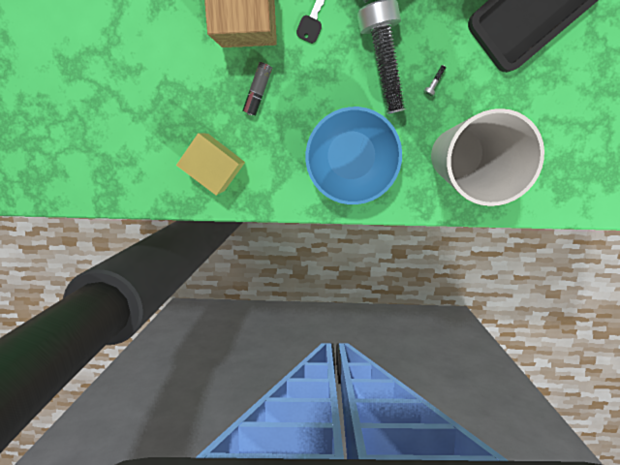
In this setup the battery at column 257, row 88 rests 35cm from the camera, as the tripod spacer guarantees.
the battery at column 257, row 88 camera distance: 35cm
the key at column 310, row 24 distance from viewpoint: 34.6cm
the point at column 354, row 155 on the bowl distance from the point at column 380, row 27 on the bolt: 10.3cm
